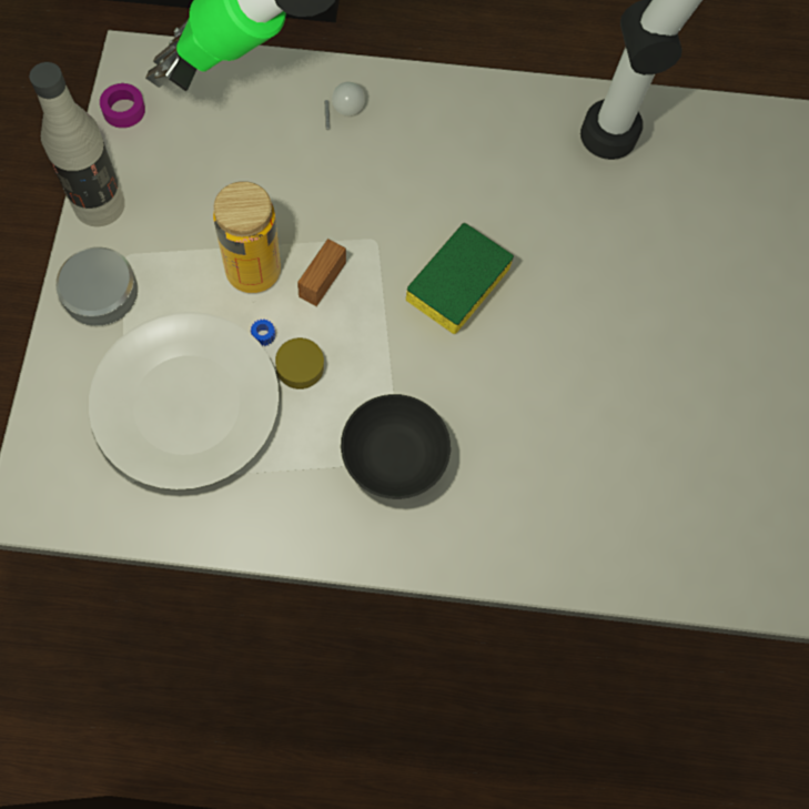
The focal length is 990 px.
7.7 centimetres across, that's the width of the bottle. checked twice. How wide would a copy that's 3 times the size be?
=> 23.1 centimetres
